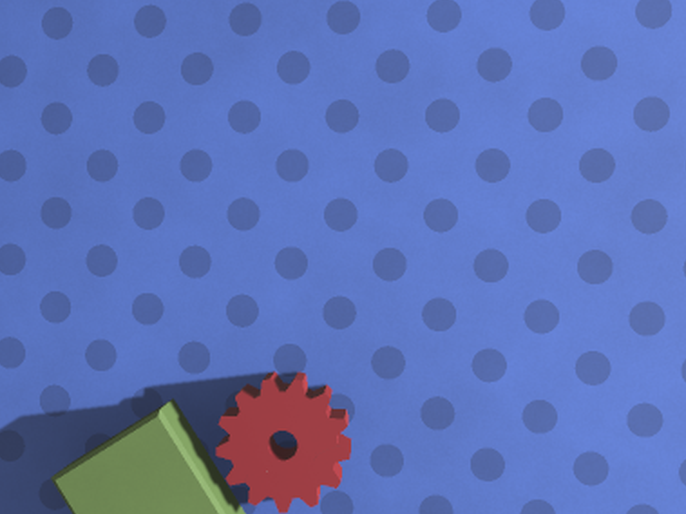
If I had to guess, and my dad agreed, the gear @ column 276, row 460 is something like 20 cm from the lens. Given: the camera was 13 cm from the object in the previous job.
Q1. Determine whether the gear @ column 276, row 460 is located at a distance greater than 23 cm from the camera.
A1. Yes

